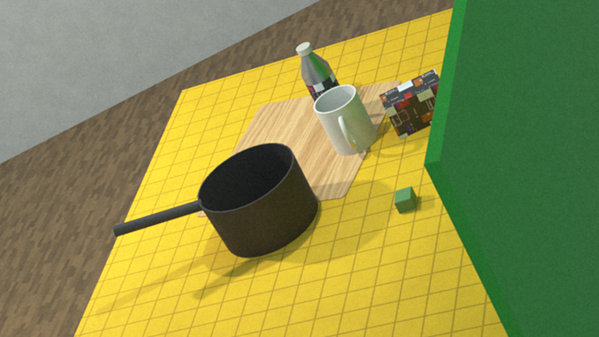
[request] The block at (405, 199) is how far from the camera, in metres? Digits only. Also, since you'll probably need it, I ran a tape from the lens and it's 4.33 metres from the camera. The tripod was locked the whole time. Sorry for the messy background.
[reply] 4.33
